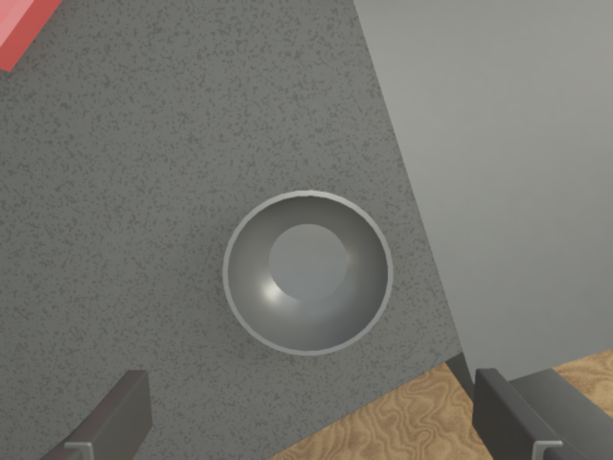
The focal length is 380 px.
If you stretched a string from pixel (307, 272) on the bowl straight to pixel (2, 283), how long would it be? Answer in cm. ~21.2 centimeters.
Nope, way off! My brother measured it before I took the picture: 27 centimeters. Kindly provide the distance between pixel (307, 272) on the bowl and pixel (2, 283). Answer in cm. 27 centimeters.
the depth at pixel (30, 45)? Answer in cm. ~30.7 centimeters.
